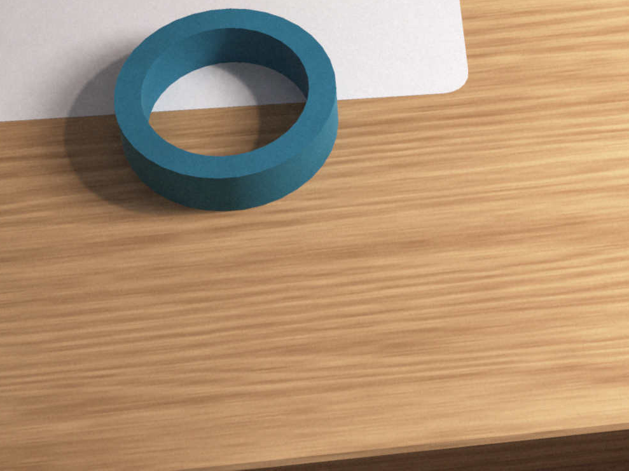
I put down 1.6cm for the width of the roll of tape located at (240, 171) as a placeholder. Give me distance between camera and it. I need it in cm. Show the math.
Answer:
Actual size: about 9.9 cm
Endpoints: (117, 119), (337, 100)
Size in the image = sqrt((337 - 117)^2 + (119 - 100)^2) = 221 px
Focal length: about 1760 px
Distance = focal length * actual size / size in the image = 1760 * 9.9 / 221 = 78.8 cm
